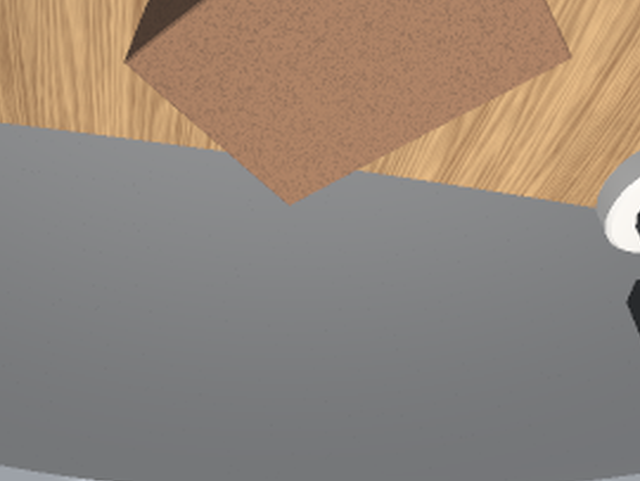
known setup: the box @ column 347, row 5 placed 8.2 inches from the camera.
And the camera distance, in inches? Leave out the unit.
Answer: 8.2
